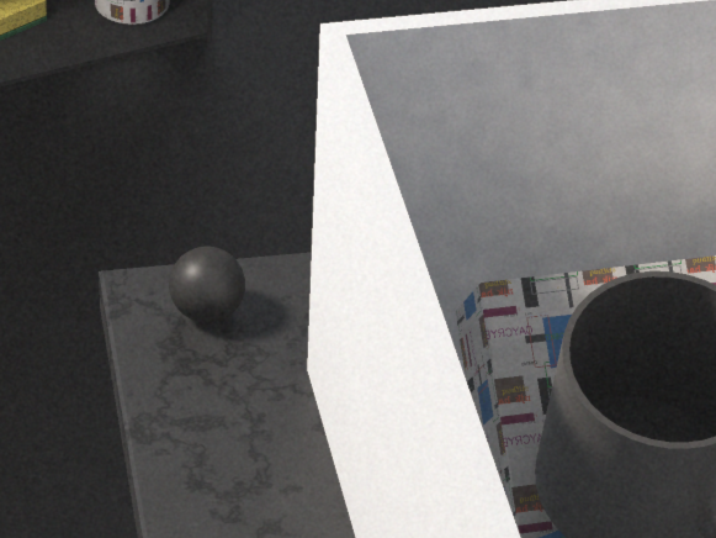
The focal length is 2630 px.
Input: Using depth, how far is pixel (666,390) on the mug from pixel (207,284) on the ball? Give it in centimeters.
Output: 28.4 centimeters.
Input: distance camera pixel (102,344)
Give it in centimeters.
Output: 226.1 centimeters.
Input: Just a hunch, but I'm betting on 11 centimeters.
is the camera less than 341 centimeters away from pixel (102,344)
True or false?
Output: True.
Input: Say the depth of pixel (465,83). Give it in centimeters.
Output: 124.1 centimeters.
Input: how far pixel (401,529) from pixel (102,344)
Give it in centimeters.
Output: 113.1 centimeters.
